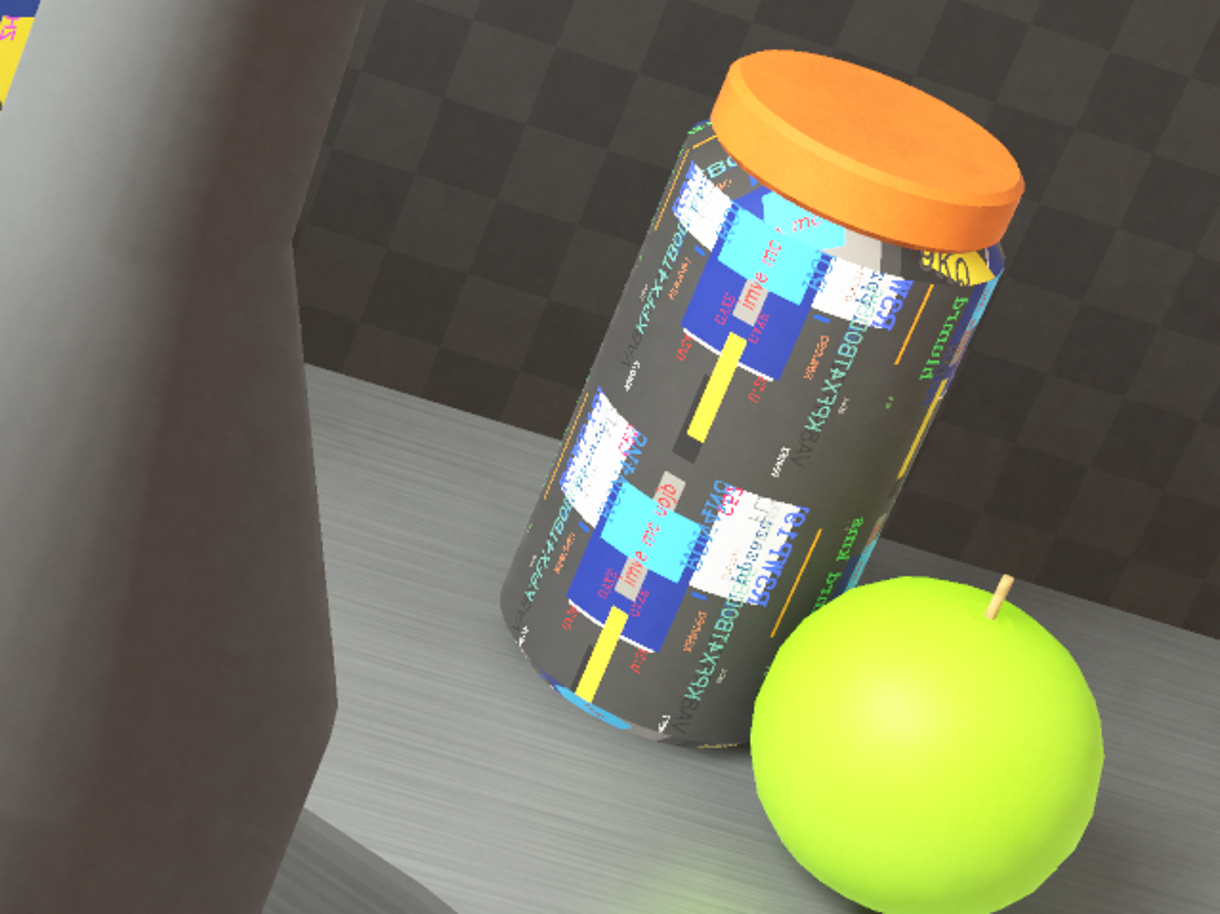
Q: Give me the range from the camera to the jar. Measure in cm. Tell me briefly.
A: Depth: 70.1 centimeters.
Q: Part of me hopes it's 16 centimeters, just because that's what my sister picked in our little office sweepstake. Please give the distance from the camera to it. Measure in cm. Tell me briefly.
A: Close to 70.1 centimeters.
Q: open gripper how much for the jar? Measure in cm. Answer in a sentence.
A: I'd say 7.5 centimeters.
